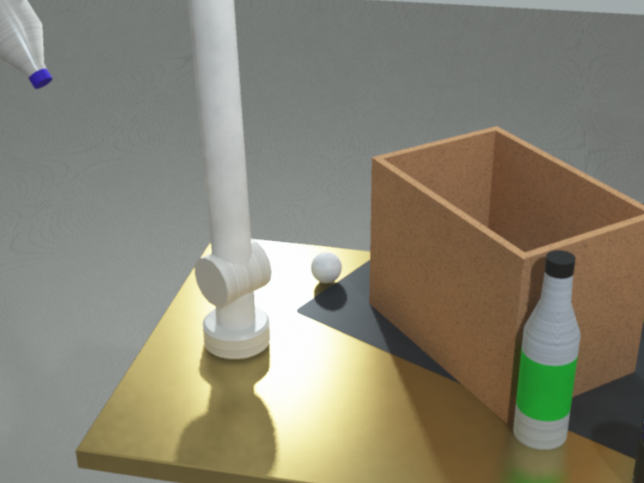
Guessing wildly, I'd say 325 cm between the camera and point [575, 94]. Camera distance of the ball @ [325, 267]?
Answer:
144.6 cm
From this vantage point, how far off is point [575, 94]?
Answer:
448.5 cm
